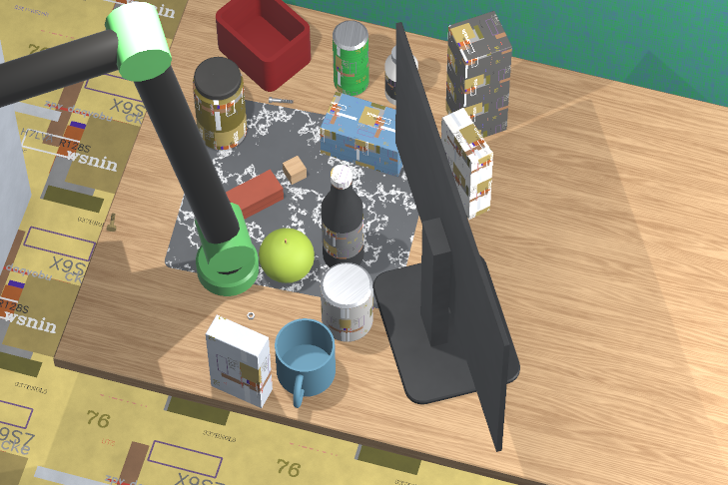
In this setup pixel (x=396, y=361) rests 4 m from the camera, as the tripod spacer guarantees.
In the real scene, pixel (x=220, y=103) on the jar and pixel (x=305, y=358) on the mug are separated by 0.4 m, point to point.
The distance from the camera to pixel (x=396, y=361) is 4 m.
